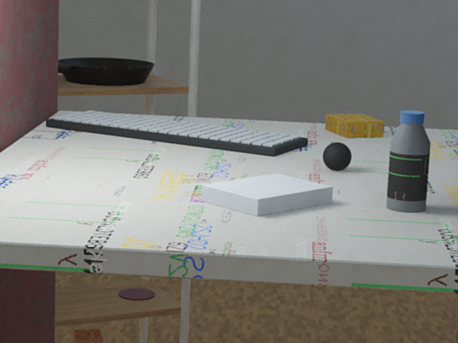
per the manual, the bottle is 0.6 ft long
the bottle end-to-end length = 0.6 ft
